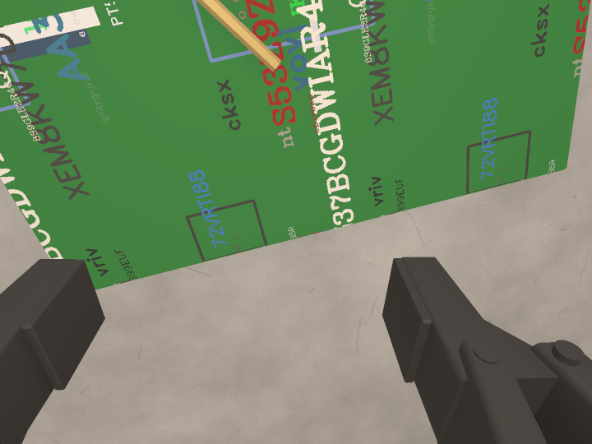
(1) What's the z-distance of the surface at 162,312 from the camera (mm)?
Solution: The surface at 162,312 has a depth from the camera of 174 millimetres.
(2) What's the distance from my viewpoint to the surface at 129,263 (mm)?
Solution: Seen from the camera, the surface at 129,263 lies at a depth of 145 millimetres.
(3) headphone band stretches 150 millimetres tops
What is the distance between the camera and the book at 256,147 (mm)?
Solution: In camera coordinates, the book at 256,147 has a depth of 132 millimetres.
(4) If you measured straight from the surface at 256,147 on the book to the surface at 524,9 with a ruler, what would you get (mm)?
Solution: Measured in 3D, the distance from the surface at 256,147 on the book to the surface at 524,9 is 108 millimetres.
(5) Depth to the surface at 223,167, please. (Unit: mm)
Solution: The surface at 223,167 sits 134 millimetres from the camera.
